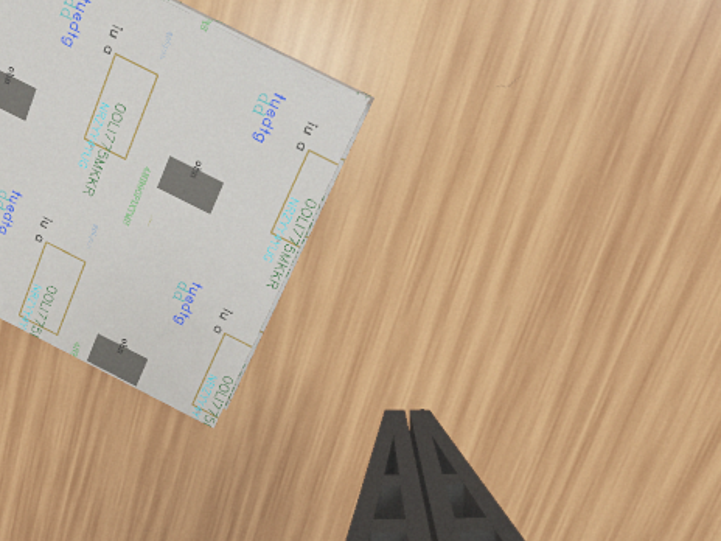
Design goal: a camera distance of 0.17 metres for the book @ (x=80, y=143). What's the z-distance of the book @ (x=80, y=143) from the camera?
0.212 metres.
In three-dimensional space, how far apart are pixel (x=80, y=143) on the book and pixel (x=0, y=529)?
0.159 metres.
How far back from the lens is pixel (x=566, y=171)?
0.21 metres.
